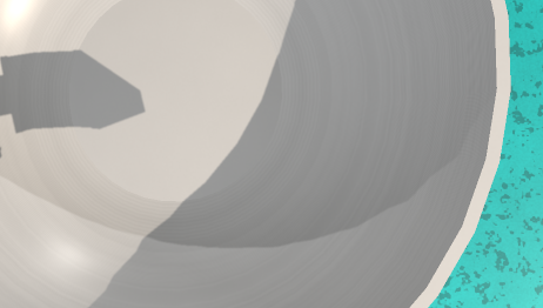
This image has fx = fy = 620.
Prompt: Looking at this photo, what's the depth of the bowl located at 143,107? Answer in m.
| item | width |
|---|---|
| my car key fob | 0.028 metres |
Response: around 0.221 metres

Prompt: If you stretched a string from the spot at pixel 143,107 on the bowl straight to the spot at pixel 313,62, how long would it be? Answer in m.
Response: around 0.062 metres

